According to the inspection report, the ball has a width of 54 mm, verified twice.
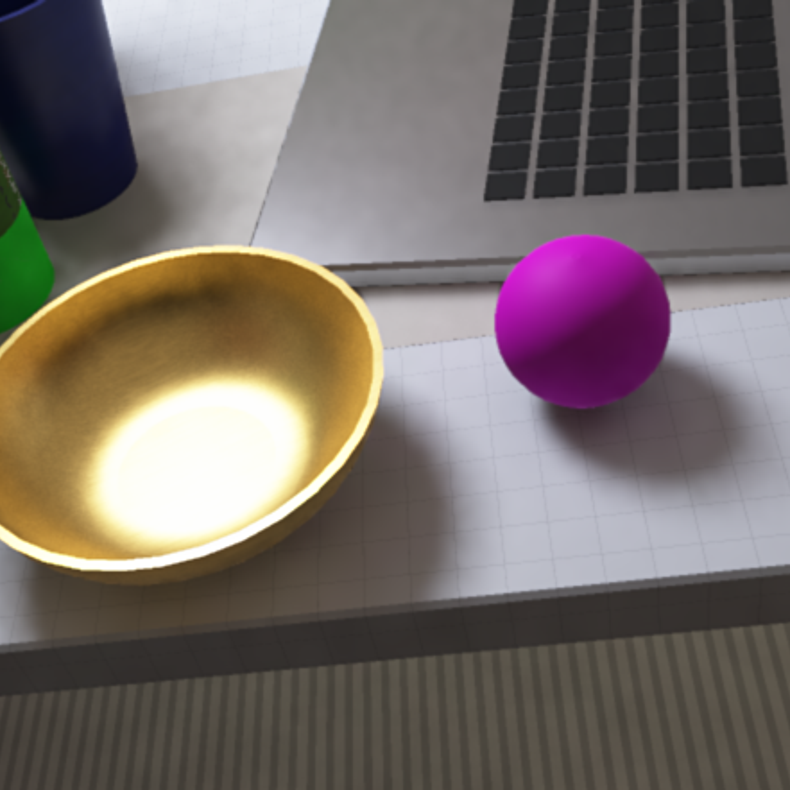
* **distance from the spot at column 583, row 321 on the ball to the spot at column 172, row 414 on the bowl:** 156 mm
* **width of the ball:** 54 mm
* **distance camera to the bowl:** 476 mm
